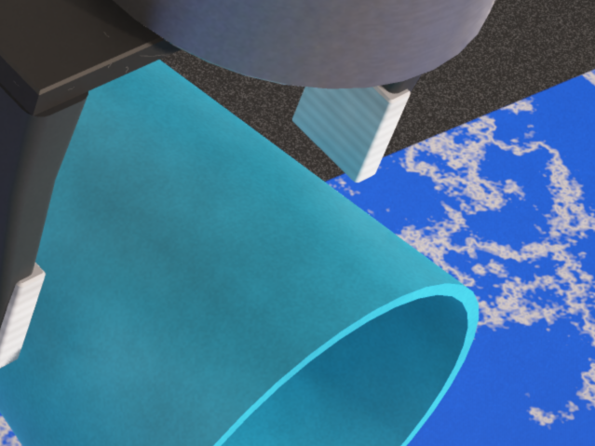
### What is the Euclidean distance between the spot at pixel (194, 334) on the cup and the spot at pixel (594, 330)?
59.1cm or so.

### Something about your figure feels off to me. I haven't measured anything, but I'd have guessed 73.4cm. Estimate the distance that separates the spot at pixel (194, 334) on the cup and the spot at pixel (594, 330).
They're about 59.1cm apart.

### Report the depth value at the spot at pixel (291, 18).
Its depth is about 45.5cm.

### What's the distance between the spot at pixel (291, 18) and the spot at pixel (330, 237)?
Roughly 8.1cm.

